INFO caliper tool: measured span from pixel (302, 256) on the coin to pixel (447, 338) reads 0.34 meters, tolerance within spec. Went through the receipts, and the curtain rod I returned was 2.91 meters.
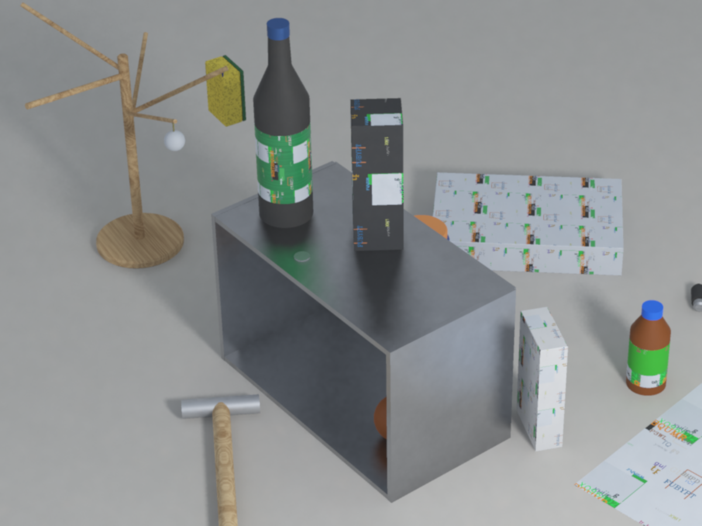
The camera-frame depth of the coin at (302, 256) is 3.86 meters.
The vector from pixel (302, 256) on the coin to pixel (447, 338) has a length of 0.34 meters.
